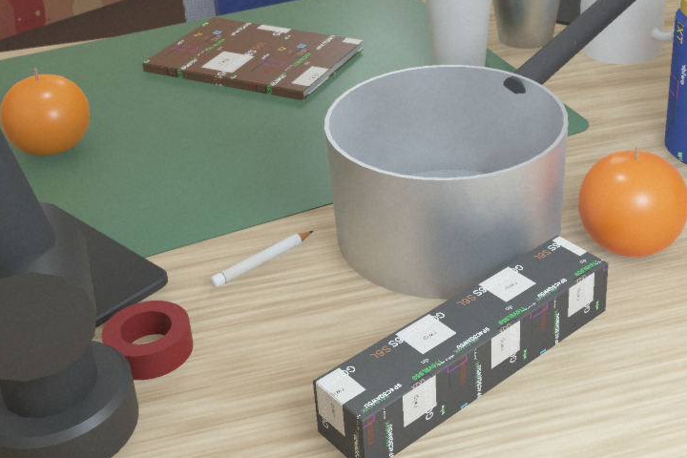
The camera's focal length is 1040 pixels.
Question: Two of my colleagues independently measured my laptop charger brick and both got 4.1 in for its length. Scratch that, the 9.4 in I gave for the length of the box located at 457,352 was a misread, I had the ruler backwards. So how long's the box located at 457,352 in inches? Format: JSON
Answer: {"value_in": 8.1}

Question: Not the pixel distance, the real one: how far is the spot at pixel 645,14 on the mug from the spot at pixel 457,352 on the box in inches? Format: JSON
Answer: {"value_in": 19.8}

